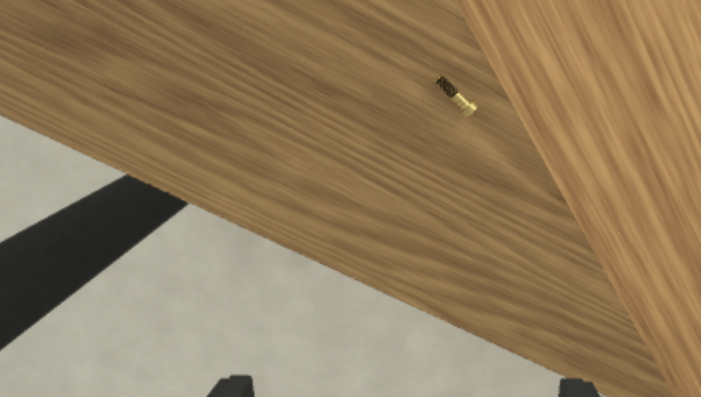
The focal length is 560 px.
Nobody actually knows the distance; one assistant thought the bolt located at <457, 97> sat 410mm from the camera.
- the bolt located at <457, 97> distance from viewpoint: 366mm
